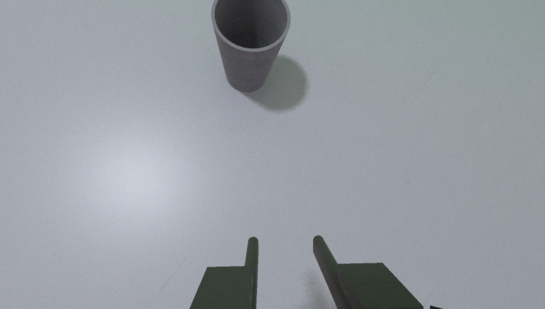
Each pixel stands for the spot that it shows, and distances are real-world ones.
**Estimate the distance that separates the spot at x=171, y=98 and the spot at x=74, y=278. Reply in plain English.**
roughly 20.9 centimeters

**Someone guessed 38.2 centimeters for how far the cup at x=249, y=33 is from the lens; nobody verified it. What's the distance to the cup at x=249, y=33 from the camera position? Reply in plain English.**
Approximately 36.2 centimeters.

